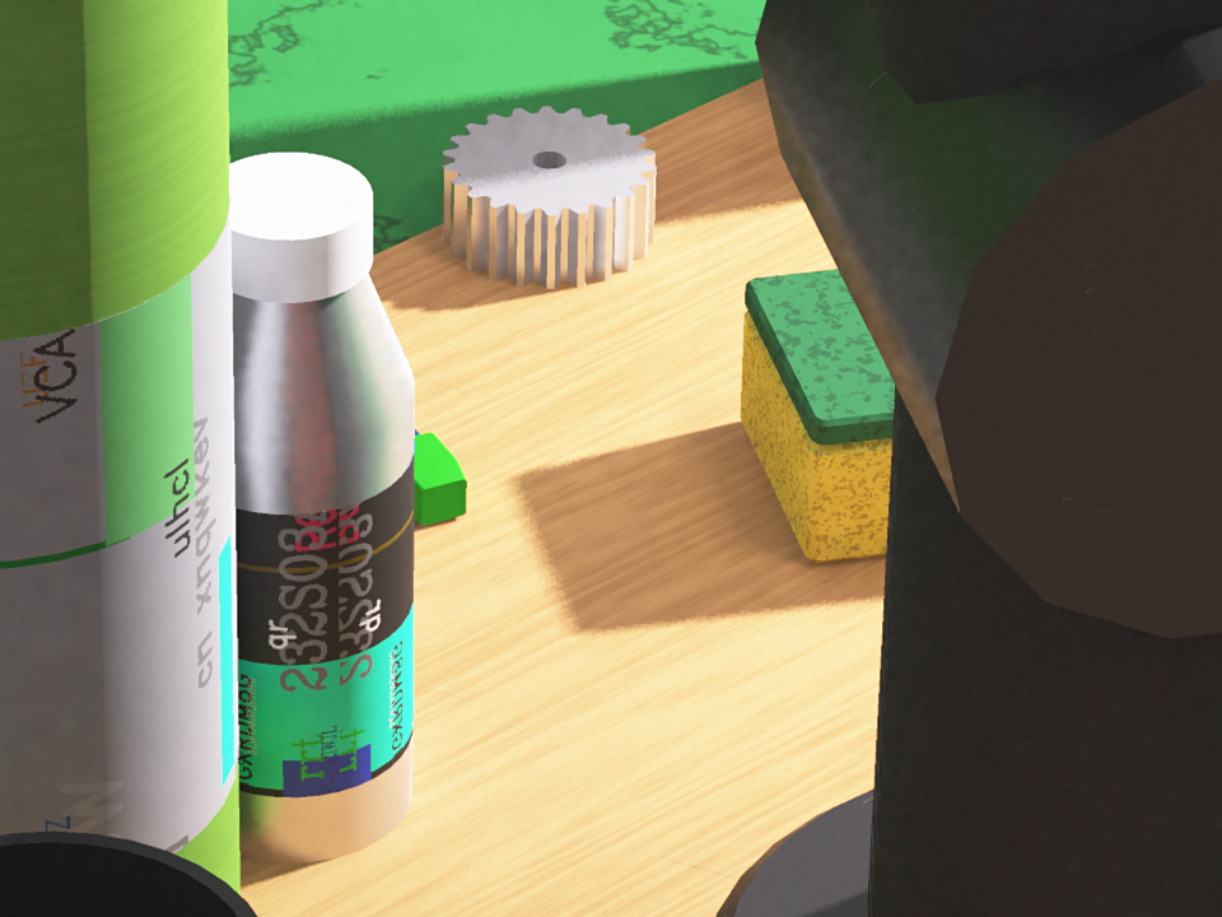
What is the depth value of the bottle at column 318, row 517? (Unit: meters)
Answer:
1.125 meters
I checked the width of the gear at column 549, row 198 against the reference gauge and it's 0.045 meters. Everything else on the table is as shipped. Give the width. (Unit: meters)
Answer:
0.045 meters
